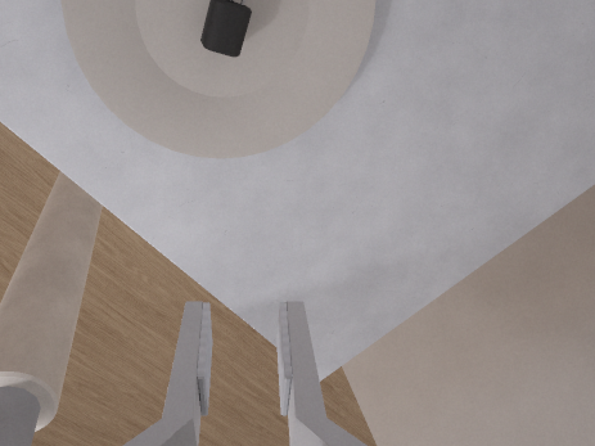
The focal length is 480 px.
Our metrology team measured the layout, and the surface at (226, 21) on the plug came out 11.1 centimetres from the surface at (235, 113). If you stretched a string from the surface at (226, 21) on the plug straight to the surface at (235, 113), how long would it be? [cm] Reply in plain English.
11.1 centimetres, going by the figure you gave.
